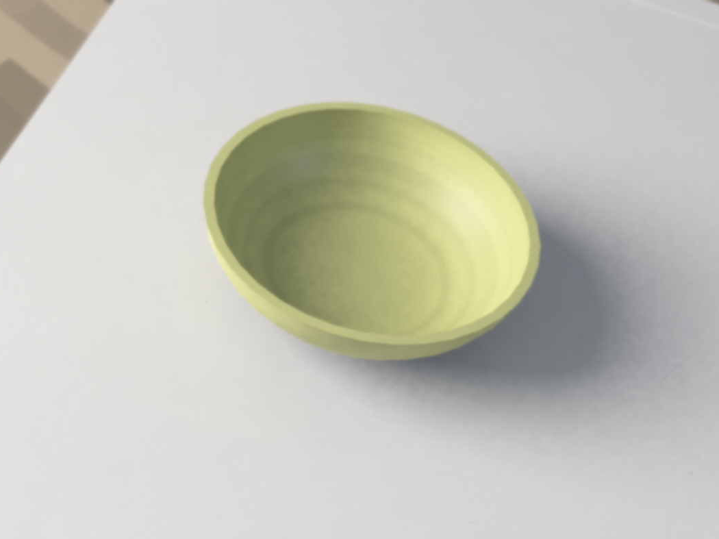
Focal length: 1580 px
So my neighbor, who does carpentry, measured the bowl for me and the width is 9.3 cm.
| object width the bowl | 9.3 cm. |
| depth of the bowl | 46.6 cm. |
